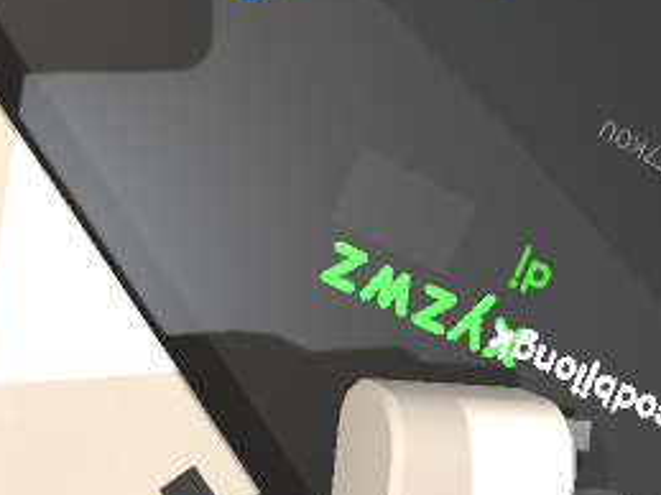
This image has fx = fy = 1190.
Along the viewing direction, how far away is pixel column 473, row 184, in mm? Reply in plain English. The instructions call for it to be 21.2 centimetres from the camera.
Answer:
Roughly 264 mm from the viewpoint.
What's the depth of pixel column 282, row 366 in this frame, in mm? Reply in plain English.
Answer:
254 mm, roughly.
